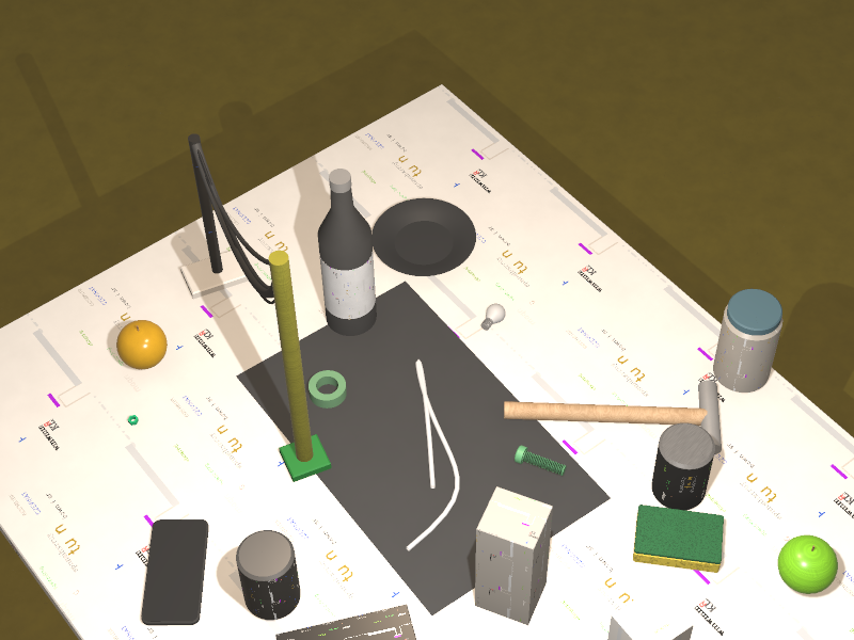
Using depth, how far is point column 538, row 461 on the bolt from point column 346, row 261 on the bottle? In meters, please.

0.39

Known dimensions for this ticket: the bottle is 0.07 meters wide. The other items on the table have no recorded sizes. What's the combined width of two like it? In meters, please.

0.14

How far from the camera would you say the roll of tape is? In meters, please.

2.17

